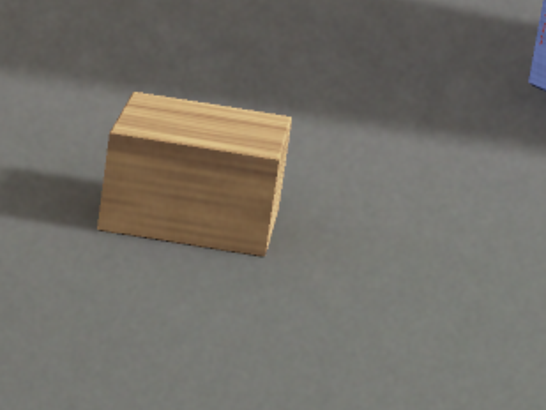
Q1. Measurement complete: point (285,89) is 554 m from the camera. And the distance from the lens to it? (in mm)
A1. 554 m can't be right. It looks like about 554mm.

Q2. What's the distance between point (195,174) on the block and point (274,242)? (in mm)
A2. Roughly 24mm

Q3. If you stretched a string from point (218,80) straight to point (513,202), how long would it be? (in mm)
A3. Roughly 93mm

